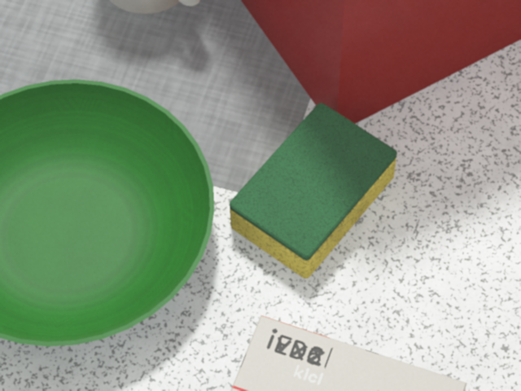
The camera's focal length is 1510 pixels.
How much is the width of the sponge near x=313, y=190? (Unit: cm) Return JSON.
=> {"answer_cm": 6.9}
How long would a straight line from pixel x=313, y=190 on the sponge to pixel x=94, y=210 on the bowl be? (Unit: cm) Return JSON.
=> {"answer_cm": 14.6}
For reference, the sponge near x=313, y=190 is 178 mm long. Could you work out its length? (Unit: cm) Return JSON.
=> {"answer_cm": 17.8}
